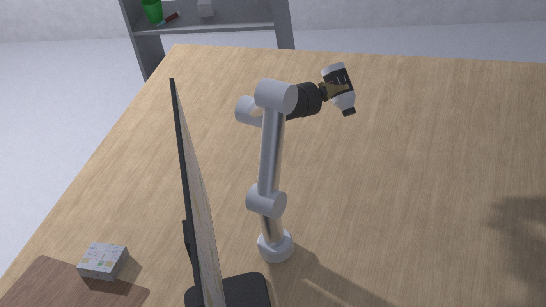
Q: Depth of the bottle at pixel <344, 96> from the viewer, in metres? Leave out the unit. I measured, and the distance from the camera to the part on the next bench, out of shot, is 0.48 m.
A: 1.5
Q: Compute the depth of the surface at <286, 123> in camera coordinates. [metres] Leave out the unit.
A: 1.78
